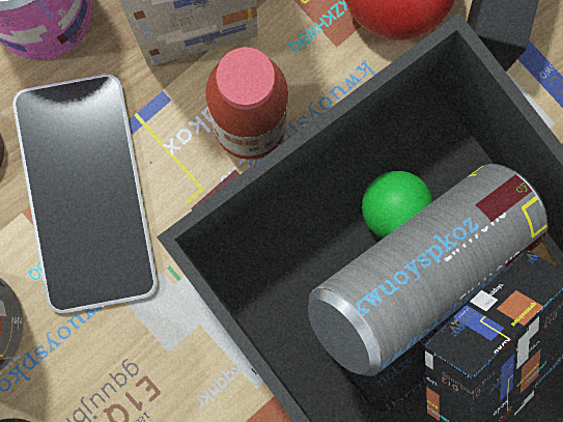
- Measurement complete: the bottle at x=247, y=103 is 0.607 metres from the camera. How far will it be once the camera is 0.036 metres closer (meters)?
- 0.571 metres
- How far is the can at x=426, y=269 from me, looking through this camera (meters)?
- 0.592 metres
